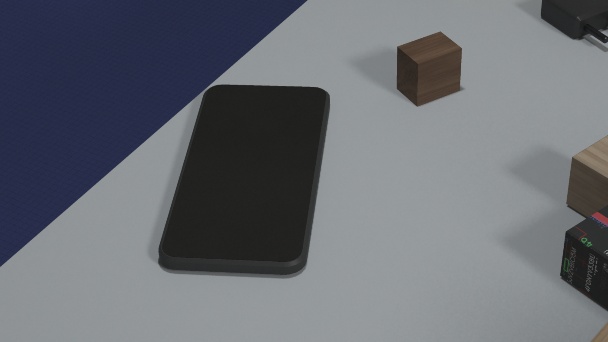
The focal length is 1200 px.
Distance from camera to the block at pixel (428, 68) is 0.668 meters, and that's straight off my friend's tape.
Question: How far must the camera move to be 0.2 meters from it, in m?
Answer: 0.468 meters.

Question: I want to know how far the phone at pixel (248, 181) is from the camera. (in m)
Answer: 0.62 meters.

